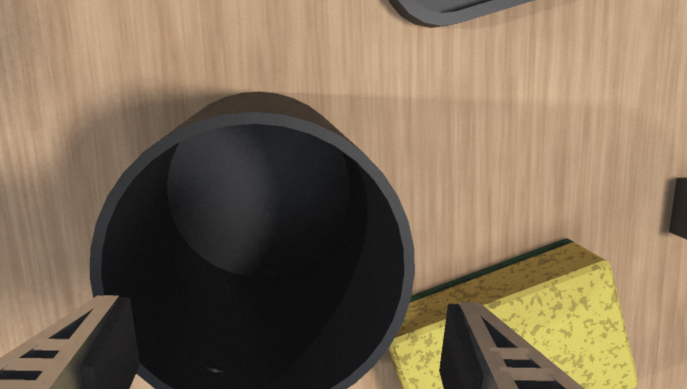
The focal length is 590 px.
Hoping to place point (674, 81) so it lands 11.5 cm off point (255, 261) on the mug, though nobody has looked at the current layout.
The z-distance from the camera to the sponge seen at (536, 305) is 26.2 cm.
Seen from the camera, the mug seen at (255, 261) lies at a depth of 27.5 cm.
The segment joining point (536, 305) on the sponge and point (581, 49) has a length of 11.9 cm.
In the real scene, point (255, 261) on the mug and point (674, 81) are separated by 21.5 cm, point to point.
